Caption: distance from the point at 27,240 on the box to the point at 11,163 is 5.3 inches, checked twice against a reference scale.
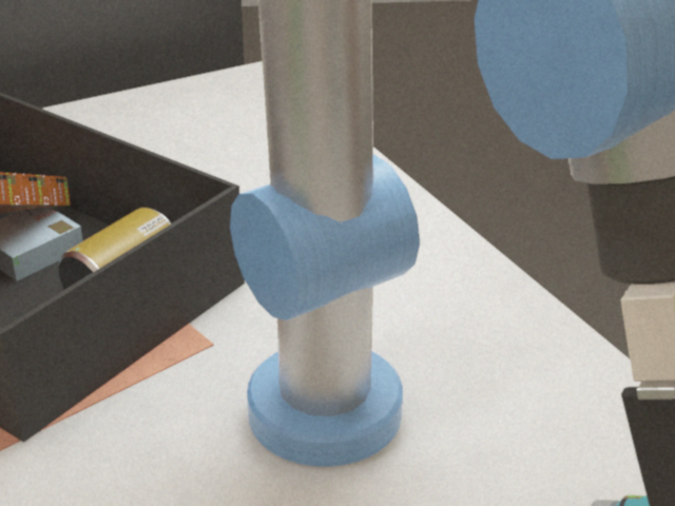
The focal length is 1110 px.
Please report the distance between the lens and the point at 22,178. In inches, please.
32.1

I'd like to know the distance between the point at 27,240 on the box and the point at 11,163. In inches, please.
5.3

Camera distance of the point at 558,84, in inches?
14.9

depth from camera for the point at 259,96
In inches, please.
44.1

